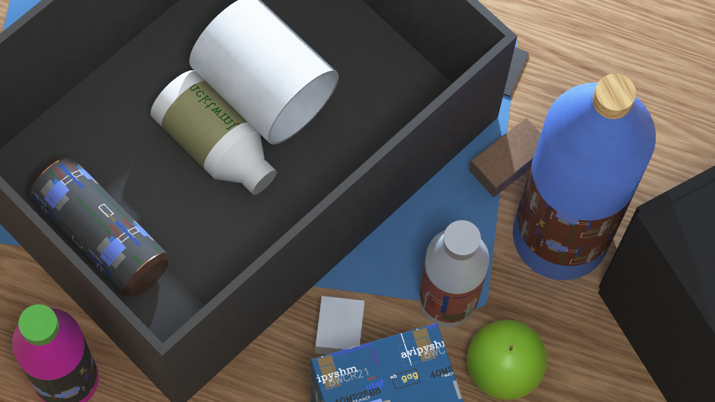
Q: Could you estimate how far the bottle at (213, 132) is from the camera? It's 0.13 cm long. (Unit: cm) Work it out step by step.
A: 0.13 cm can't be right, so I'll go by the picture.
Real size ~ 12.7 cm
Opposite edges: (166, 86), (267, 186)
Size in pixels = sqrt((267 - 166)**2 + (186 - 86)**2) = 142 px
Focal length ~ 1750 px
Depth = focal length * real size / size in pixels = 1750 * 12.7 / 142 = 156.5 cm
